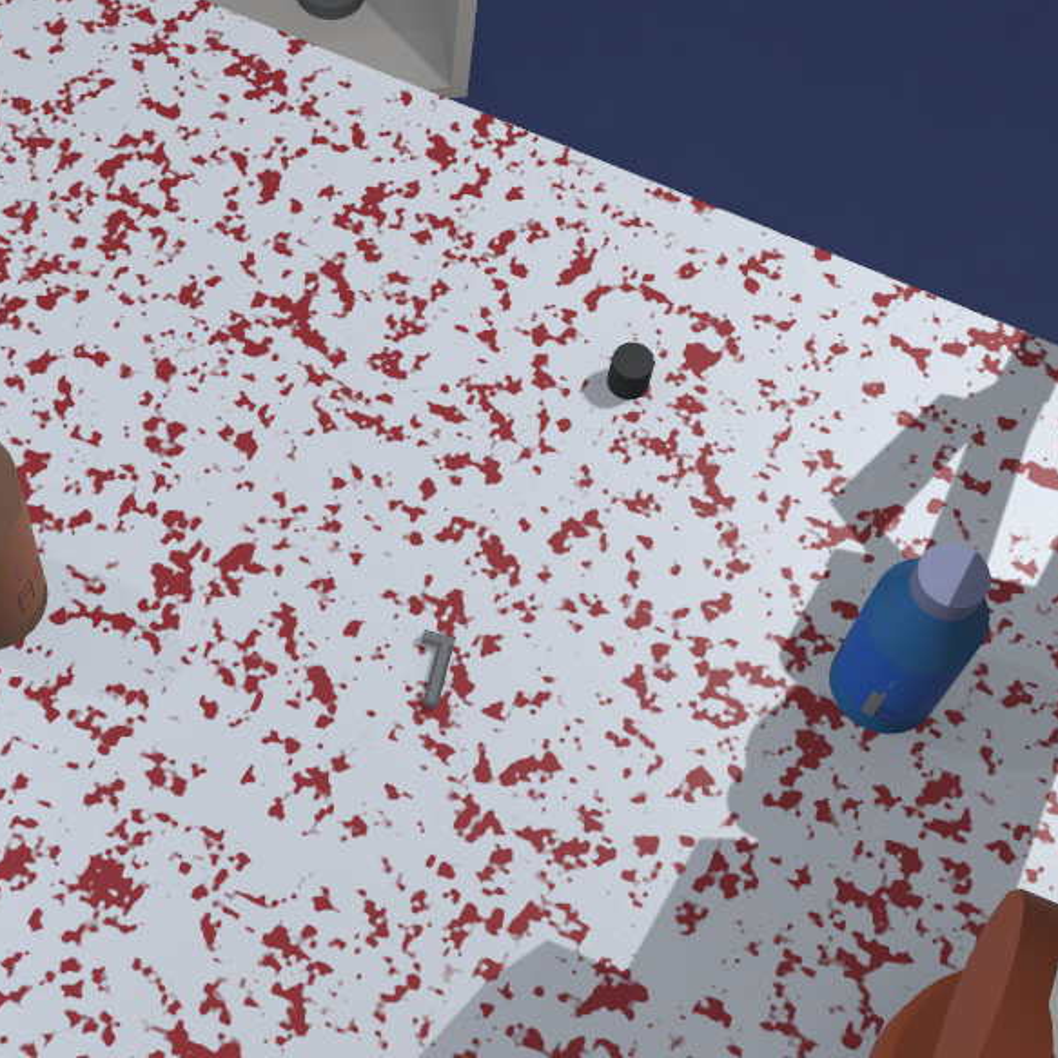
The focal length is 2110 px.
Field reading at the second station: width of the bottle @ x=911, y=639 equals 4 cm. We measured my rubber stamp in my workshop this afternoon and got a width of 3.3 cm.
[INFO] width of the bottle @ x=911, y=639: 4 cm
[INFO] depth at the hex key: 81.4 cm
